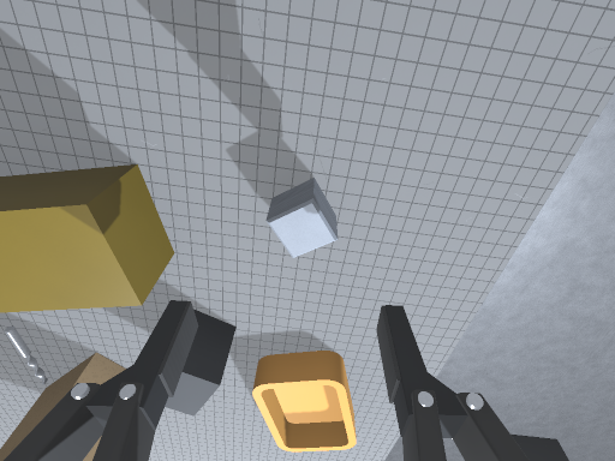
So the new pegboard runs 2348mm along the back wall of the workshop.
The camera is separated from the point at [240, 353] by 254mm.
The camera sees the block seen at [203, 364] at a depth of 203mm.
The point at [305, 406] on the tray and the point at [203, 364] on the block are 130mm apart.
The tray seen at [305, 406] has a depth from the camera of 288mm.
